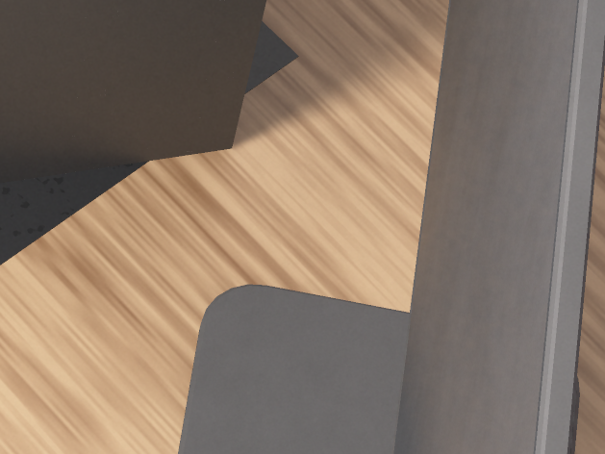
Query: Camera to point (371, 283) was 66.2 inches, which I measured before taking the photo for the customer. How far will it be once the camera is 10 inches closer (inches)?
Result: 56.2
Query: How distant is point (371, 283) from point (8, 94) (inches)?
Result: 9.5
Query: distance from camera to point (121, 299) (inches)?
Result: 65
